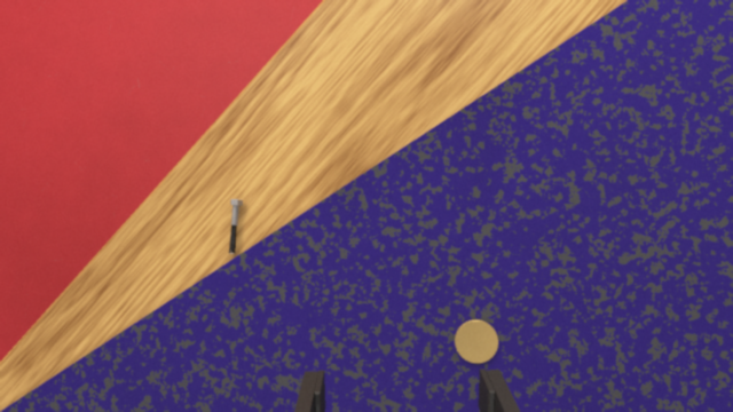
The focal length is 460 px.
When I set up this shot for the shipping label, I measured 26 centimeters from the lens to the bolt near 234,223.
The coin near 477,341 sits 24.8 centimeters from the camera.
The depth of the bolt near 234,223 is 26 centimeters.
